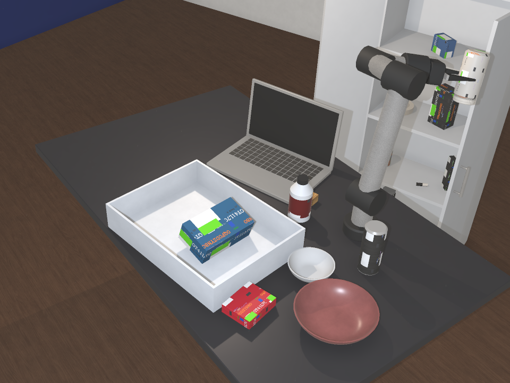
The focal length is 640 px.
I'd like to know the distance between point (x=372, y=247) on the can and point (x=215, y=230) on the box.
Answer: 0.37 m
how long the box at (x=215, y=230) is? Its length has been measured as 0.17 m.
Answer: 0.17 m
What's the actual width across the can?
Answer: 0.05 m
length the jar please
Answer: 0.14 m
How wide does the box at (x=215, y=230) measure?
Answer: 0.11 m
